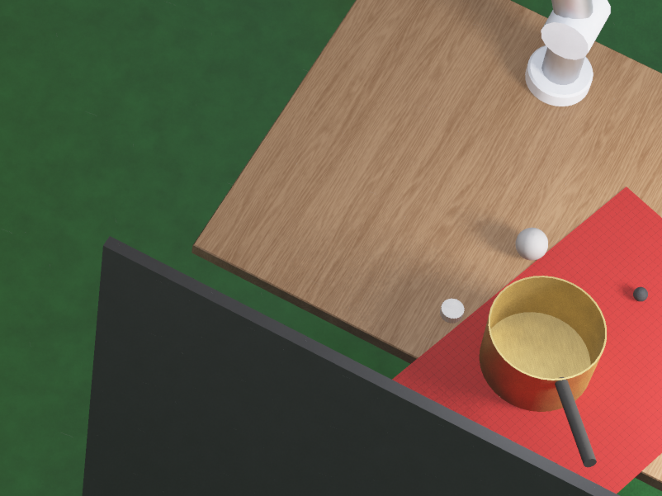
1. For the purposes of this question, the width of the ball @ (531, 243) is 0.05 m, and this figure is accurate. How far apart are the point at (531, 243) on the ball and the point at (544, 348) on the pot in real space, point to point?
approx. 0.17 m
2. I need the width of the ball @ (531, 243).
0.05 m
